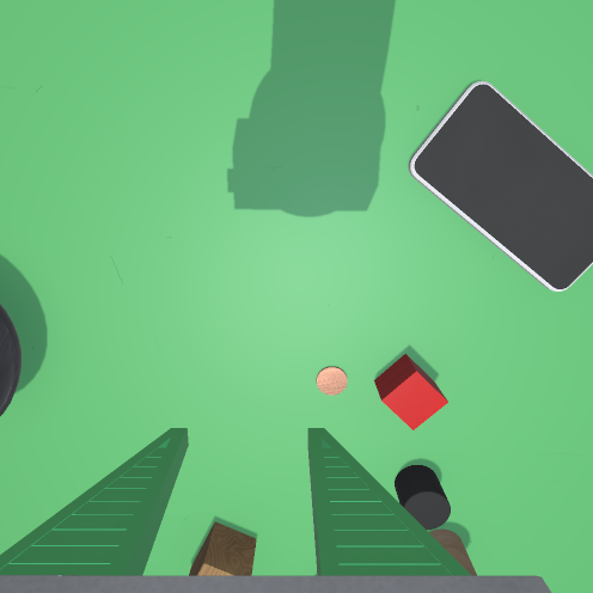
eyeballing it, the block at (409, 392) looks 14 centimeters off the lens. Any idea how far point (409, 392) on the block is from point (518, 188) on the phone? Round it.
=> Looks like 15 centimeters.
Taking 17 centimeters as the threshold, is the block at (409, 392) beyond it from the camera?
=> yes
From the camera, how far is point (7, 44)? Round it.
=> I'd say 24 centimeters.
